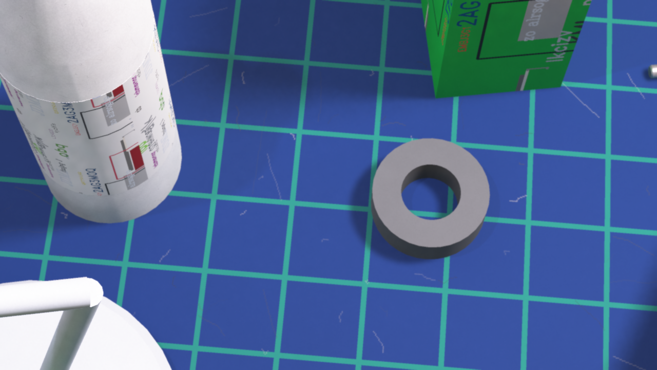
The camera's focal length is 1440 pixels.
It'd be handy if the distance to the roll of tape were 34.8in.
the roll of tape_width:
2.4in
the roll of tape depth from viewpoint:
30.5in
